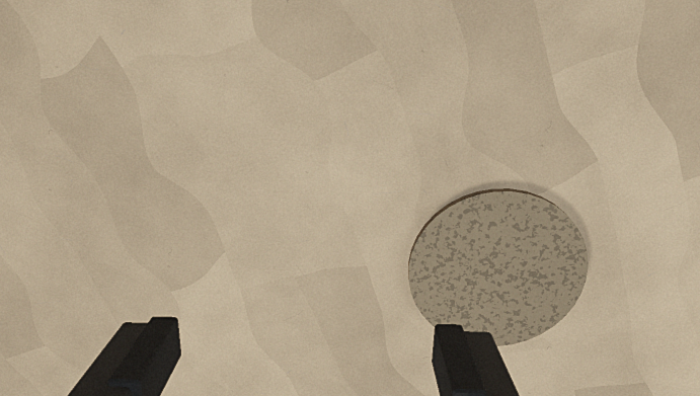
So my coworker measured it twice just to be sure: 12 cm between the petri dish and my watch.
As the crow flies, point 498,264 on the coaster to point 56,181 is 22 cm.
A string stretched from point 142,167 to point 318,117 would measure 9 cm.
